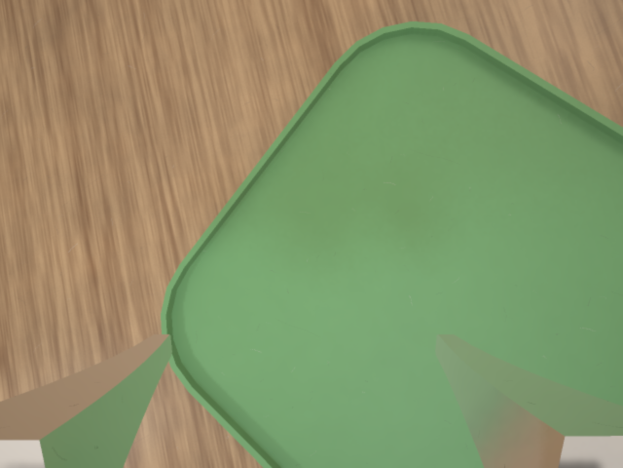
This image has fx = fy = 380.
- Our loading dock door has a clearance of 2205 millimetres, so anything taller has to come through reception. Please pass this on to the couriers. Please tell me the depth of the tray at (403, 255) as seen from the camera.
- 258 millimetres
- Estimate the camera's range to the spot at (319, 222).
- 271 millimetres
